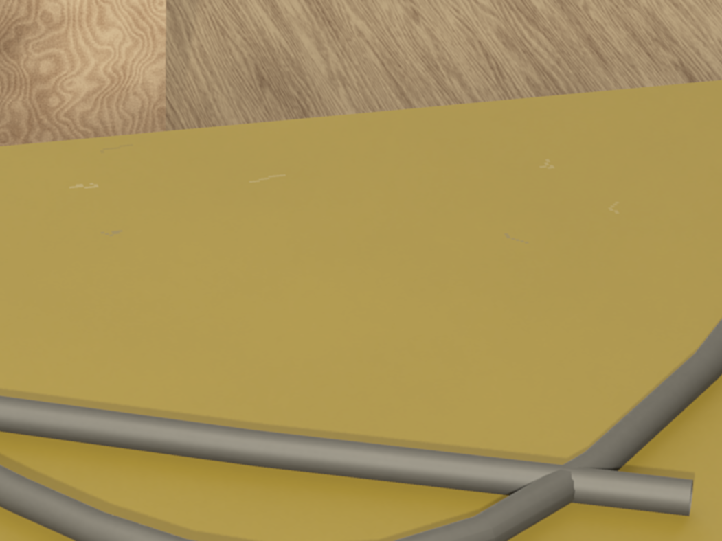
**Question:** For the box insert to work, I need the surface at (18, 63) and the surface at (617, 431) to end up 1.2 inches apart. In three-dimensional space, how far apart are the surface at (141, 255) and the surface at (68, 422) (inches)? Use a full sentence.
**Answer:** The segment joining the surface at (141, 255) and the surface at (68, 422) has a length of 2.9 inches.

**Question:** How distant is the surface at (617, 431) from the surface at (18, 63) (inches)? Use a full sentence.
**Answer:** From the surface at (18, 63) to the surface at (617, 431) it is 79.8 inches.

